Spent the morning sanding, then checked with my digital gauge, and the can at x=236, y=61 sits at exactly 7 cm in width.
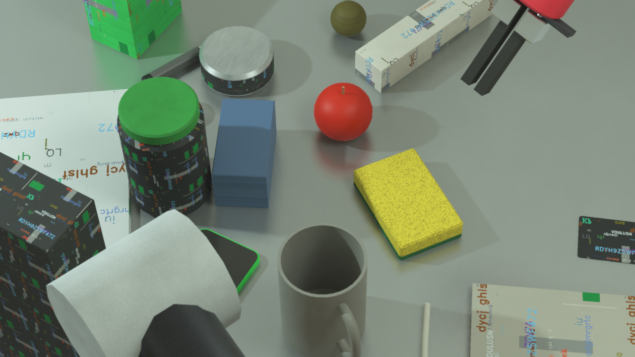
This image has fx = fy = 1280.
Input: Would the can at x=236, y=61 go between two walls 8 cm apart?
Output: Yes.
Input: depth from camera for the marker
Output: It's 124 cm away.
